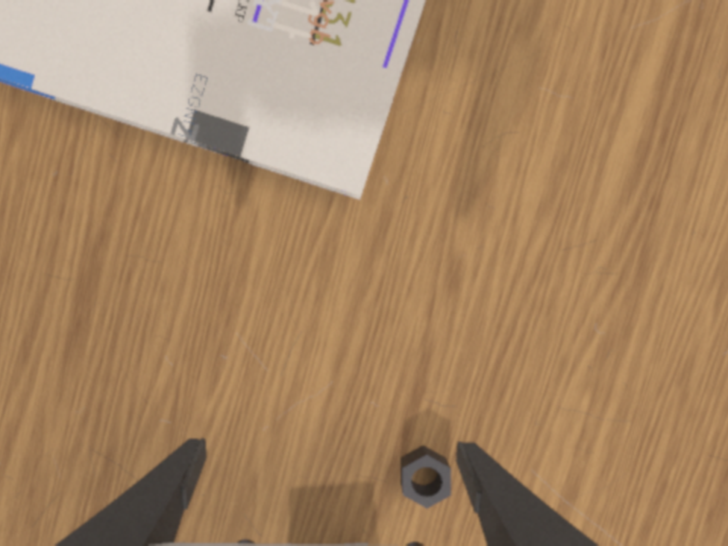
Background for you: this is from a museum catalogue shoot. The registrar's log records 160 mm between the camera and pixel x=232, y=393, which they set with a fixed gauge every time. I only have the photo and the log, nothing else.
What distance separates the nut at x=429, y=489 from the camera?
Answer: Depth: 160 mm.
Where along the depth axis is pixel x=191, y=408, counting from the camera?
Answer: The depth is 160 mm.
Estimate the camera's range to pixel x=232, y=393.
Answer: According to the information above, 160 mm.
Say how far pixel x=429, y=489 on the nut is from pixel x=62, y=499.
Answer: 126 mm
